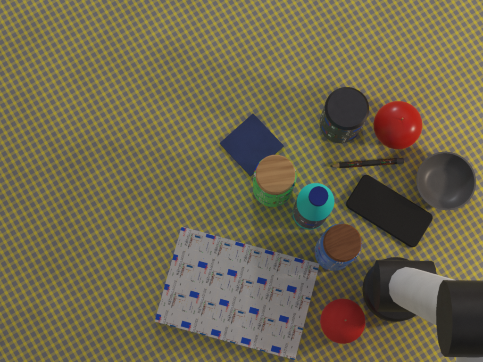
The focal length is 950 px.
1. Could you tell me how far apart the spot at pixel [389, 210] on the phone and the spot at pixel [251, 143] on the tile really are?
~0.27 m
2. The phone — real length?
~0.14 m
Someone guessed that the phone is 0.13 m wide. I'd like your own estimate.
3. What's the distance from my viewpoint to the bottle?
~1.49 m
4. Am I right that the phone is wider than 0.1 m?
nope
